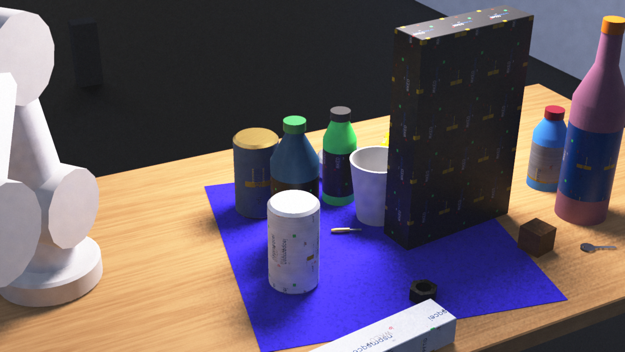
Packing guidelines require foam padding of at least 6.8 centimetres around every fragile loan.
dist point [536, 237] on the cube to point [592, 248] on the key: 9.3 centimetres
